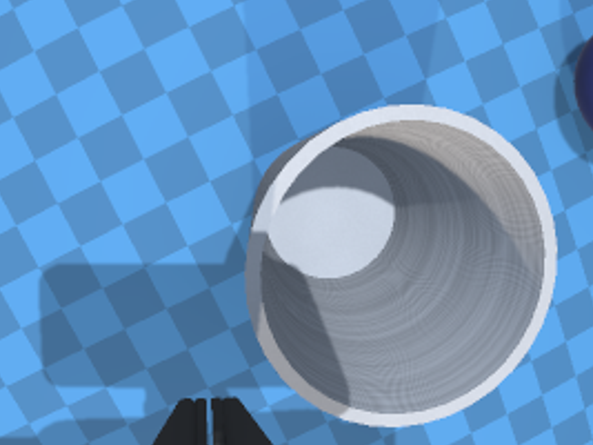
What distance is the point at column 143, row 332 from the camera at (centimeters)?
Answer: 22.4 cm
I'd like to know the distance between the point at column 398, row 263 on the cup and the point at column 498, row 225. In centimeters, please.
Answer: 5.3 cm
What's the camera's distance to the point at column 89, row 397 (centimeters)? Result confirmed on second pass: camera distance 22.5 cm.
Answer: 22.5 cm
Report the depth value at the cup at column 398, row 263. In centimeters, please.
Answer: 21.4 cm
